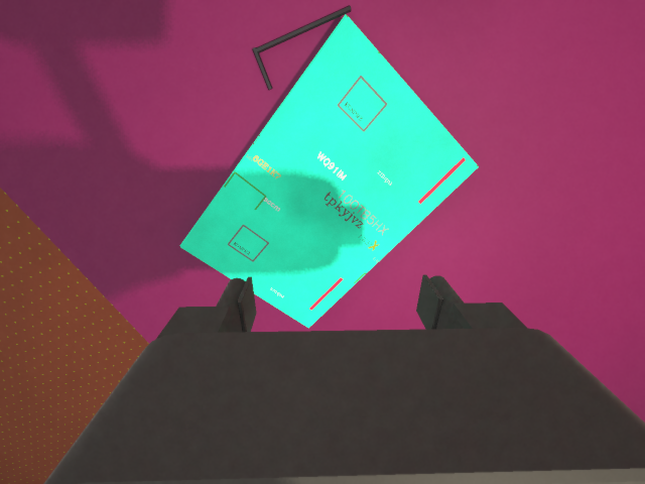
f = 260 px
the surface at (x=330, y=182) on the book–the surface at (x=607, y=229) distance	26 cm
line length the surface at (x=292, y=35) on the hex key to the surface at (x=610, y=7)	21 cm
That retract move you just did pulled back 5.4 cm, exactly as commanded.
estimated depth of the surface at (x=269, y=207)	21 cm
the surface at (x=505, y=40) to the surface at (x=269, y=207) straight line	20 cm
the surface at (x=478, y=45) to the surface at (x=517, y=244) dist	17 cm
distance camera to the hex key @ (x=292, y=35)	17 cm
